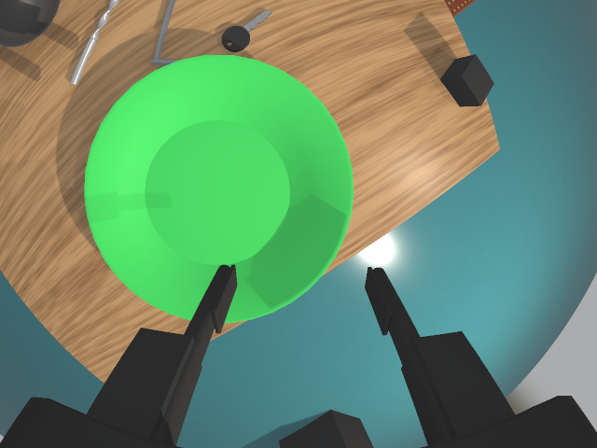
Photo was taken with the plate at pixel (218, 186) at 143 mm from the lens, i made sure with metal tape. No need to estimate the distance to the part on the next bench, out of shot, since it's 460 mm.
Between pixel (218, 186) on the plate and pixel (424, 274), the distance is 935 mm.
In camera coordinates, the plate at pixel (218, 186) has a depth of 143 mm.
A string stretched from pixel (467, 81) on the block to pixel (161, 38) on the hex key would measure 189 mm.
